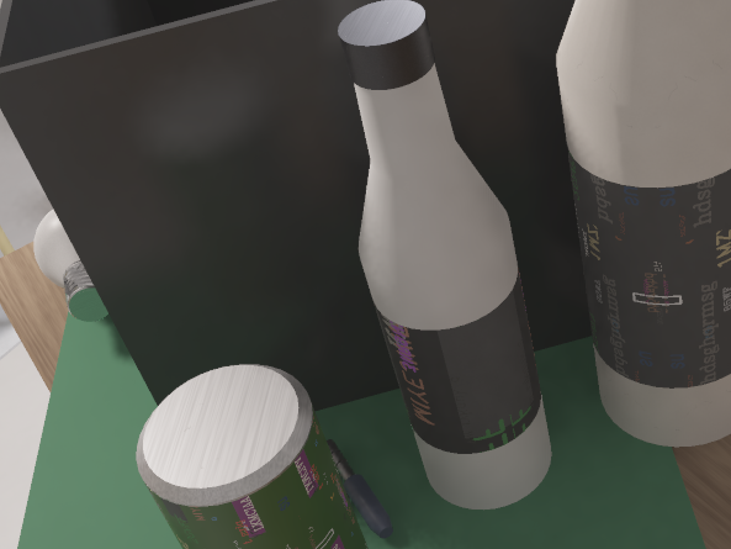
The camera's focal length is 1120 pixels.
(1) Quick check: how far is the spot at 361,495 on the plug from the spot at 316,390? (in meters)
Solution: 0.071 metres
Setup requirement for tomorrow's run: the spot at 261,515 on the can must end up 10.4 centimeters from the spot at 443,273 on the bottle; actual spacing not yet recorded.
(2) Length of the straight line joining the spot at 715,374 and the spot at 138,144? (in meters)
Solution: 0.26 metres
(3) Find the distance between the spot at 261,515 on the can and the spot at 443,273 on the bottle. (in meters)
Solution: 0.108 metres
